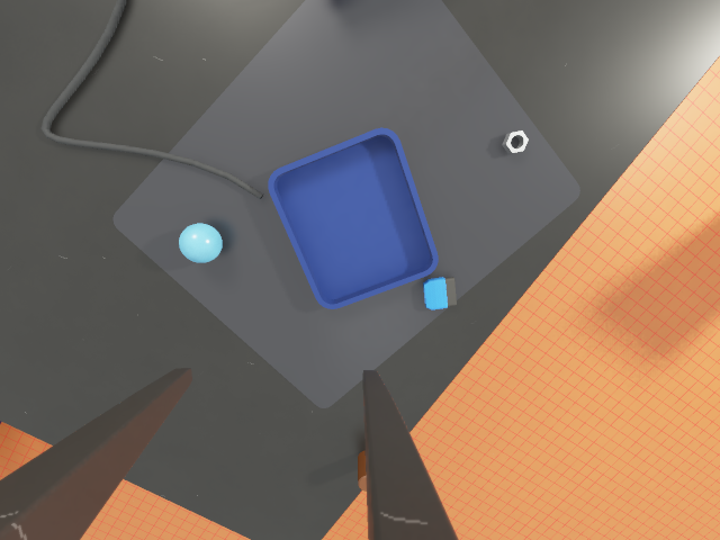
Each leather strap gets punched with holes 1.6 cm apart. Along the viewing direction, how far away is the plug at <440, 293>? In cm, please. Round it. 38 cm.
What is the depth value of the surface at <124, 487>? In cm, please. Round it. 122 cm.
